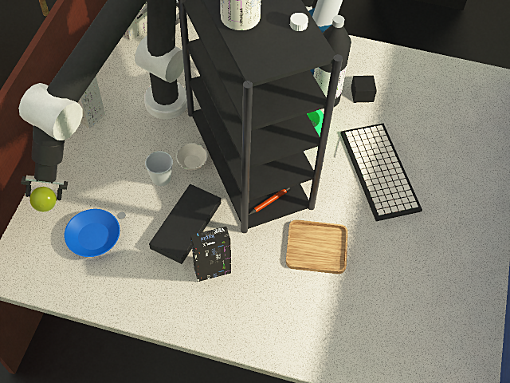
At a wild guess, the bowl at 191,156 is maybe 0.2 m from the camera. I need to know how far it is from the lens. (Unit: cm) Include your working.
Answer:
Physical size ≈ 8.4 cm
Edges: (176, 156), (206, 156)
Apparent size = 206 − 176 = 30 px
Focal length ≈ 690 px
Distance from the camera = focal length × physical size ÷ apparent size = 690 × 8.4 ÷ 30 = 193.2 cm
